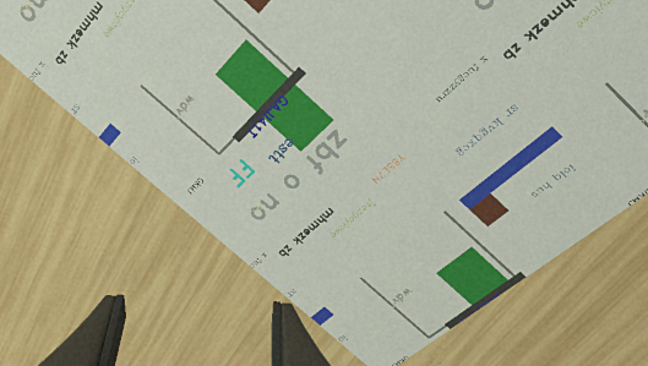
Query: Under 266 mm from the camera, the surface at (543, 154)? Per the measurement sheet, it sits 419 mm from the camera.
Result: no
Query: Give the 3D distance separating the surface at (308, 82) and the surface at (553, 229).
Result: From the surface at (308, 82) to the surface at (553, 229) it is 159 mm.
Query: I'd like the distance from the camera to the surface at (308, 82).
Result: The distance from the camera to the surface at (308, 82) is 418 mm.
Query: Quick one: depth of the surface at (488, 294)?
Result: The z-distance from the camera to the surface at (488, 294) is 462 mm.
